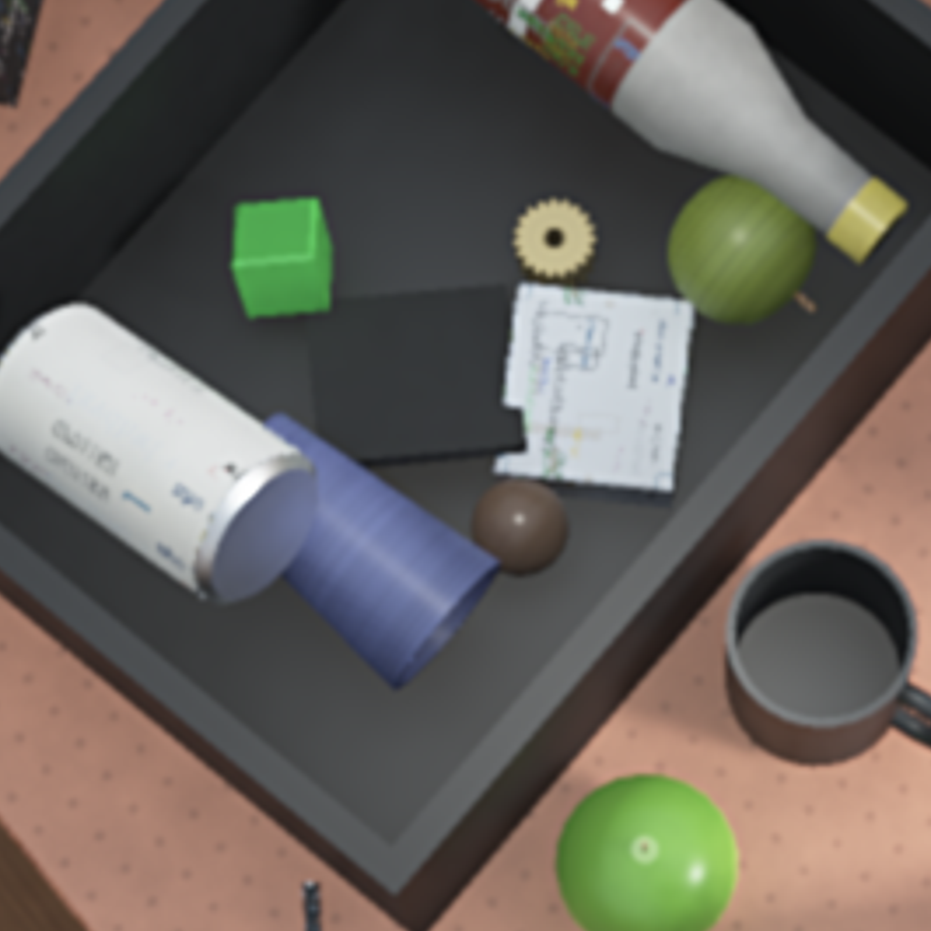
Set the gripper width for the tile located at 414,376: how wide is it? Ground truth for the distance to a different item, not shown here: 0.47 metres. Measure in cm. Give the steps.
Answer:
Distance ≈ 144.1 cm
Endpoints: (314, 386), (506, 369)
Apparent size = √((506 - 314)² + (386 - 369)²) = 193 px
Focal length ≈ 3520 px
Actual size = distance · apparent size / focal length = 144.1 · 193 / 3520 = 7.9 cm
